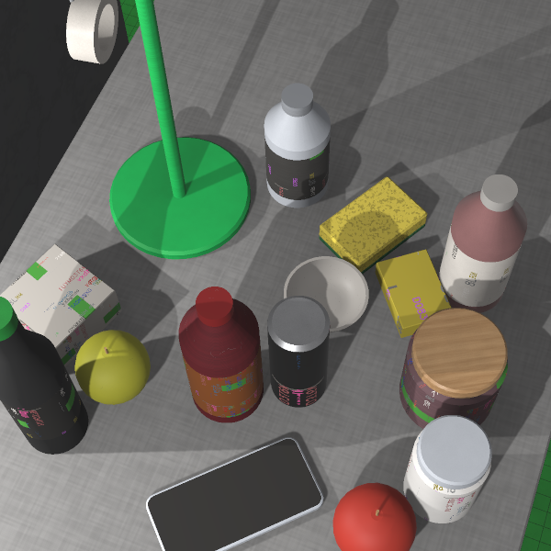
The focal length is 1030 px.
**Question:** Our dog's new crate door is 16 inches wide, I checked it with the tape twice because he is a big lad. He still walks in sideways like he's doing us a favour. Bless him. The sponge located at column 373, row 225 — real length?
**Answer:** 3.9 inches

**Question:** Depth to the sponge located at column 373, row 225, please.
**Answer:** 40.9 inches

